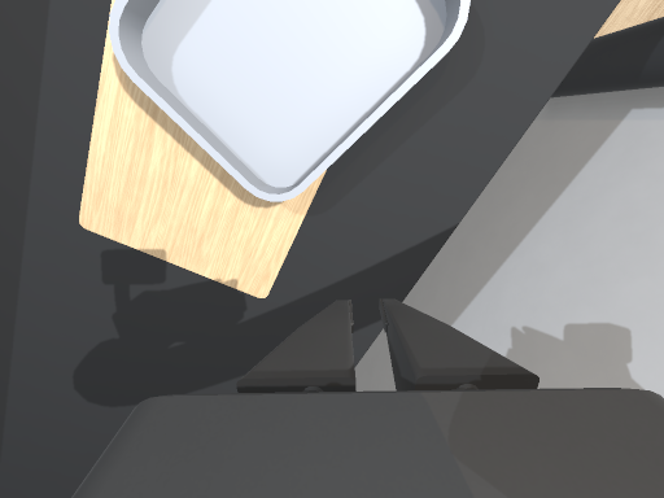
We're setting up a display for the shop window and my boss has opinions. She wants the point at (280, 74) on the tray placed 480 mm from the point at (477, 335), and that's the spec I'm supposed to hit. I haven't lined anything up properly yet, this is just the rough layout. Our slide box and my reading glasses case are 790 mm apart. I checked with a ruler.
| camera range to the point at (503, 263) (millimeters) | 621 |
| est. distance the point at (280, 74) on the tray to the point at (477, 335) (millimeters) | 577 |
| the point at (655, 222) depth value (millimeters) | 400 |
